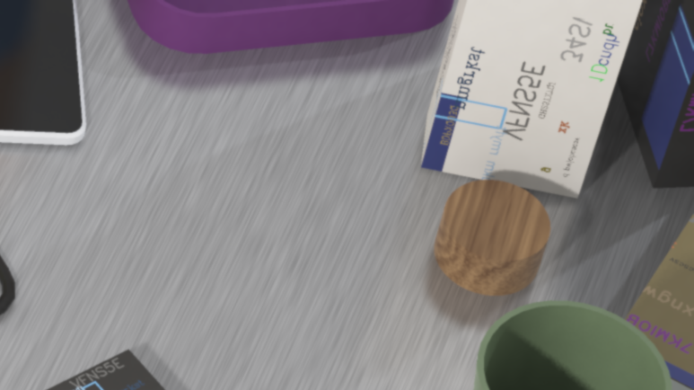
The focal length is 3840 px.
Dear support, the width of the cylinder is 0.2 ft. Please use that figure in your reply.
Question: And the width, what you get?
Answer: 0.2 ft

